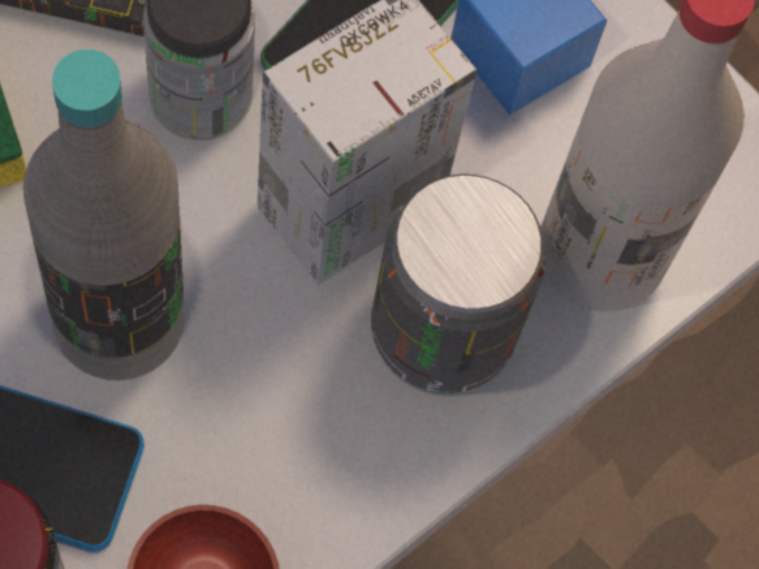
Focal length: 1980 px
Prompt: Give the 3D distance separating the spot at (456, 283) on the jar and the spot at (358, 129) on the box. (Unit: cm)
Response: 9.4

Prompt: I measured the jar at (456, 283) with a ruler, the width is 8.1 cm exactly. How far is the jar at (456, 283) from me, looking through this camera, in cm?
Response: 100.8

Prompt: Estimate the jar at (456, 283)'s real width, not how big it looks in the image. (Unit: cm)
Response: 8.1

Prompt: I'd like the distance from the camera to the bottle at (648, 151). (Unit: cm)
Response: 96.1

